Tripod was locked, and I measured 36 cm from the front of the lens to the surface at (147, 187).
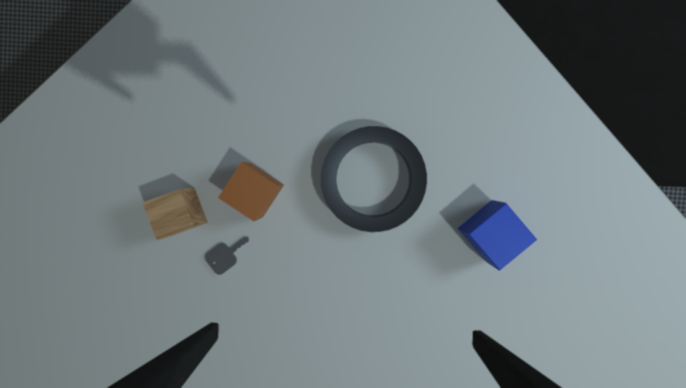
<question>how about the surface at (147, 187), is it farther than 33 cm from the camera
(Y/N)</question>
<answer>Y.</answer>
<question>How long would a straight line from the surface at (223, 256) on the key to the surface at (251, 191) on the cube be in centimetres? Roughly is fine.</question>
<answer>About 7 cm.</answer>
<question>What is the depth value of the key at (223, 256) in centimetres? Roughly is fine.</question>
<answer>About 36 cm.</answer>
